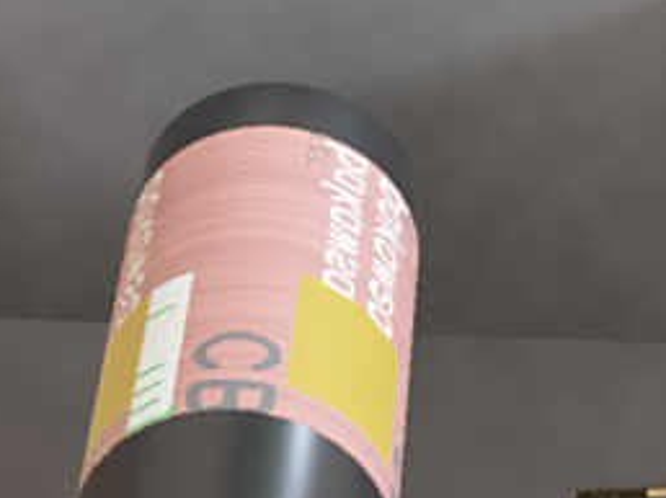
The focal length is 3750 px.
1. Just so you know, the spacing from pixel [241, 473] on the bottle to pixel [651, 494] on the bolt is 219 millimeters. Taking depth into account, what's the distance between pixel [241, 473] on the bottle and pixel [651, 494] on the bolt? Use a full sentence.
The straight-line distance between pixel [241, 473] on the bottle and pixel [651, 494] on the bolt is 219 millimeters.
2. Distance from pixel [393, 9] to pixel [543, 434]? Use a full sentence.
Measured in 3D, the distance from pixel [543, 434] to pixel [393, 9] is 126 millimeters.
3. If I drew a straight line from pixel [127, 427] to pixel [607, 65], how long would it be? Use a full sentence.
The direct distance between pixel [127, 427] and pixel [607, 65] works out to 187 millimeters.
